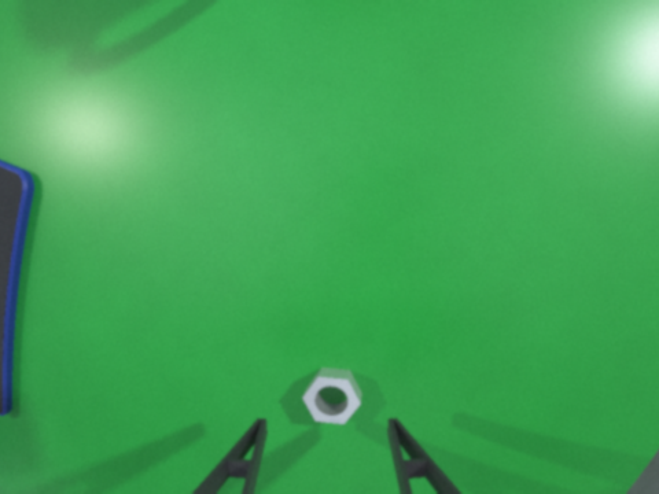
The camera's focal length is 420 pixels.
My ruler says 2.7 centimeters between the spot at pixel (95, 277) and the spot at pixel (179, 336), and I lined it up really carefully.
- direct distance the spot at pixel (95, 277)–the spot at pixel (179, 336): 2.7 centimeters.
